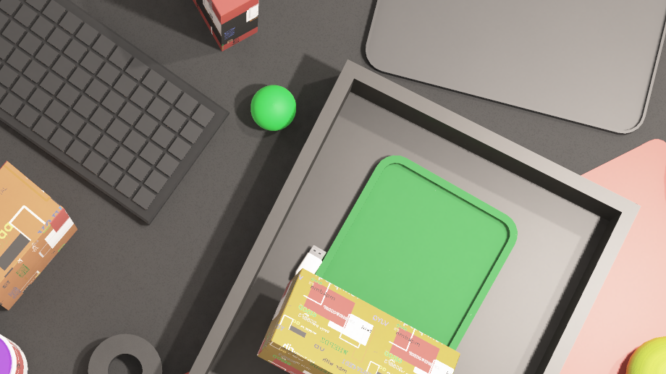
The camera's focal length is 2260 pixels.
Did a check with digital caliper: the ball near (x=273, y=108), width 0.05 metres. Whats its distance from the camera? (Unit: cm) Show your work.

True size ~ 5.0 cm, as given
Edge pixels: (250, 108), (295, 108)
Size in pixels = 295 - 250 = 45 px
Depth = focal length * true size / size in pixels = 2260 * 5.0 / 45 = 251.1 cm
